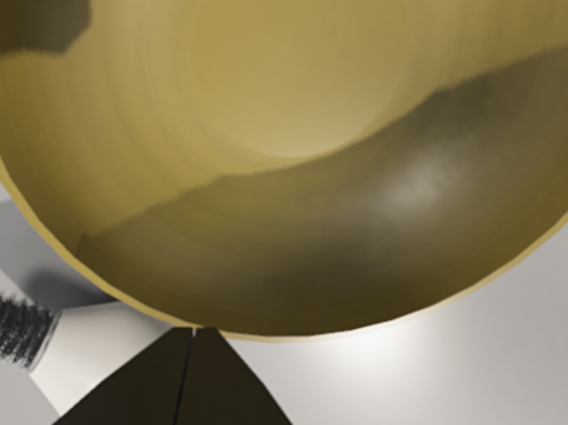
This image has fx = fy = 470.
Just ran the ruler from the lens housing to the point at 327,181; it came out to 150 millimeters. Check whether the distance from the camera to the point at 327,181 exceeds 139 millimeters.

Yep.

